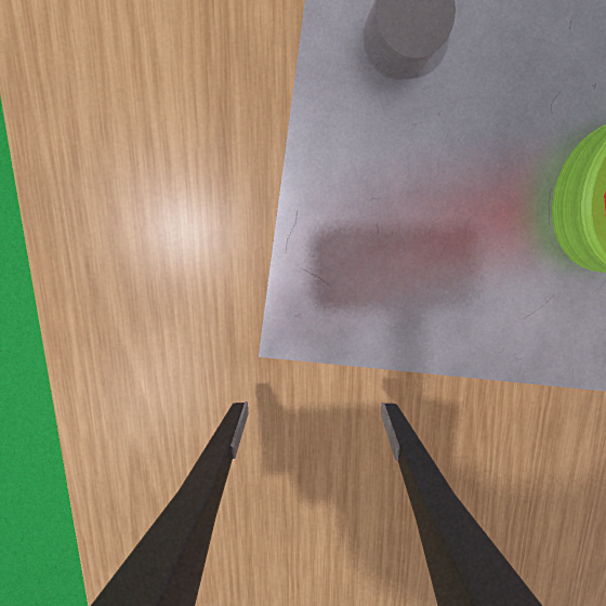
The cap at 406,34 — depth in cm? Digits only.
13.6
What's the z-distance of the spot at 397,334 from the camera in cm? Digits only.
18.3
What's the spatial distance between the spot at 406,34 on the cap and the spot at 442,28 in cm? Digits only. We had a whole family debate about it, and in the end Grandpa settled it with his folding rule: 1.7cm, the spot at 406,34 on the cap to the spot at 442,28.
1.7
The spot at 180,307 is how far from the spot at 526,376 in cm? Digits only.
21.9
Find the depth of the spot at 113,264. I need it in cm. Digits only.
15.4
